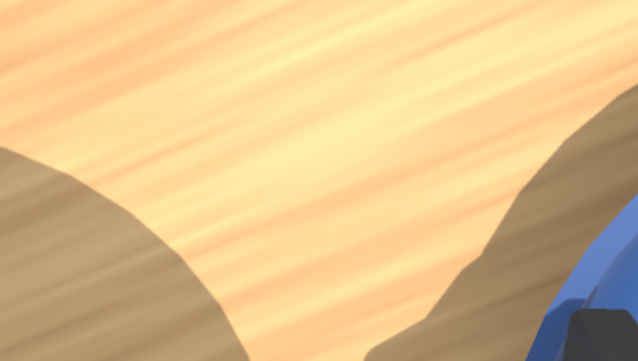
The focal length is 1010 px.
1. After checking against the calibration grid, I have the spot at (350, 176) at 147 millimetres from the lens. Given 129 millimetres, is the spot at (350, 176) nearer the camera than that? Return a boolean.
false
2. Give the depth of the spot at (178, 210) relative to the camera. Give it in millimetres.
146 millimetres
